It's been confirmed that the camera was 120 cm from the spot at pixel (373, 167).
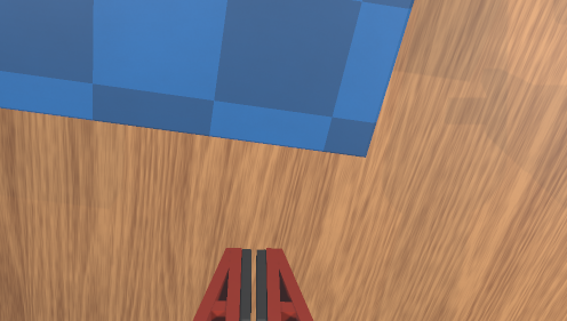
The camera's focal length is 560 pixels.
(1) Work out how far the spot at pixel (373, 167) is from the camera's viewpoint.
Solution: 120 cm
